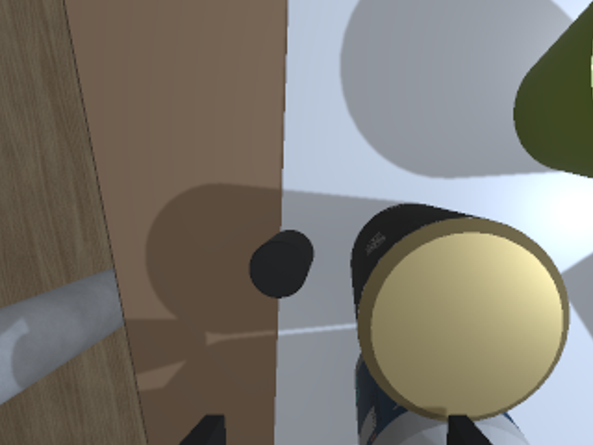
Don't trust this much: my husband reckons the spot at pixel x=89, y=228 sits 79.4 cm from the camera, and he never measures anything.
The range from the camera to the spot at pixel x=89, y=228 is 109.4 cm.
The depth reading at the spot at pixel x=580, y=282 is 24.5 cm.
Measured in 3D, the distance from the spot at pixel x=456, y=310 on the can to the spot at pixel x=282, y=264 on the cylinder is 9.3 cm.
